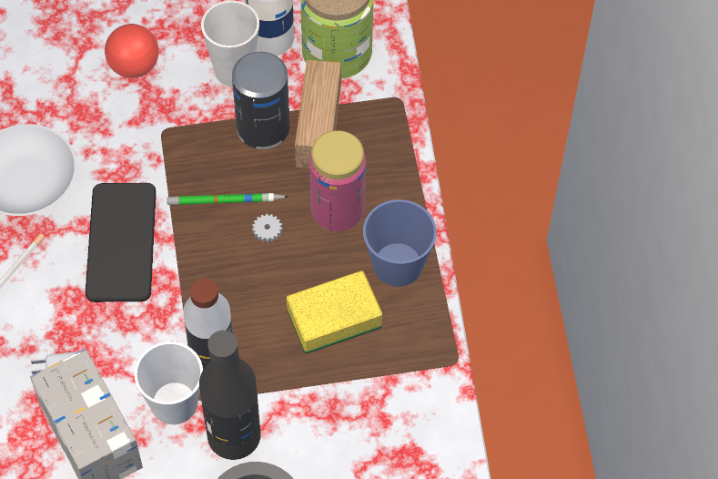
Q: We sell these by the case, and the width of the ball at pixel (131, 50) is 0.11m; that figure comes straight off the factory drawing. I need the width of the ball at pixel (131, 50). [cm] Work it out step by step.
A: Actual span ≈ 11.0 cm, as given
There's nothing to calculate: the width is 11.0 cm.
